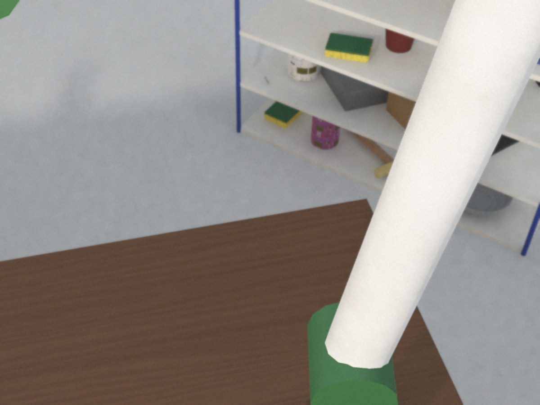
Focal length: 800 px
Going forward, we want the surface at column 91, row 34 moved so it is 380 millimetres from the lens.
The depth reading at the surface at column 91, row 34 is 2471 millimetres.
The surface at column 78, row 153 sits 2090 millimetres from the camera.
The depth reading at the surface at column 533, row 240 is 1904 millimetres.
